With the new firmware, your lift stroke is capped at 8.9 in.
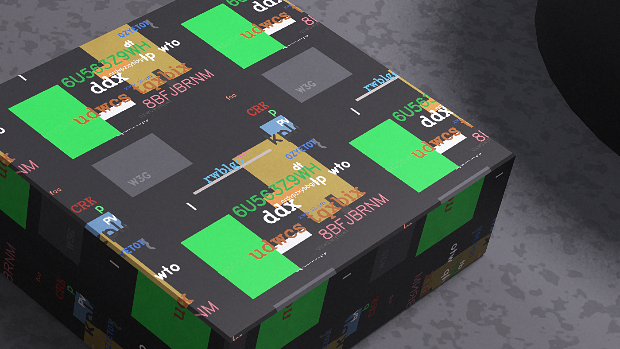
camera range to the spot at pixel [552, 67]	25.8 in
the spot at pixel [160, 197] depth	20.3 in
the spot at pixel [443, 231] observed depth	21.6 in
